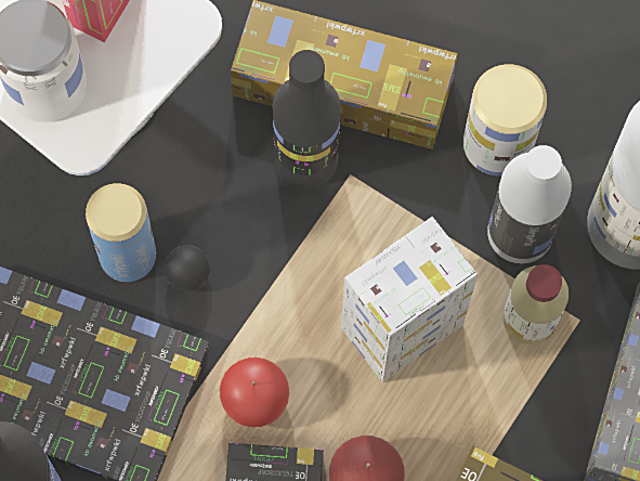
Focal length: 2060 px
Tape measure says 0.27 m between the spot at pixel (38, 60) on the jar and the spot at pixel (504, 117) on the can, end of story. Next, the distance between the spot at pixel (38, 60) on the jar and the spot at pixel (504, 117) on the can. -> 0.27 m
